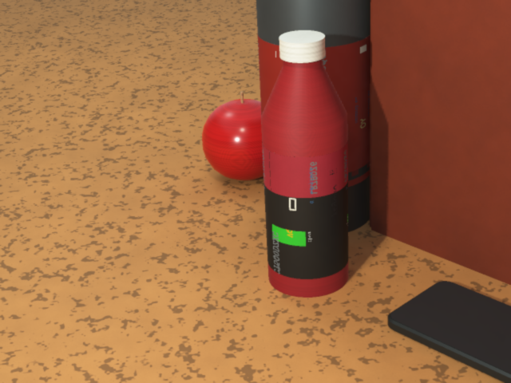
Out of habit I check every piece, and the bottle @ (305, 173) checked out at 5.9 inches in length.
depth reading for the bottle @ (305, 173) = 20.3 inches
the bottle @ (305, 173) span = 5.9 inches
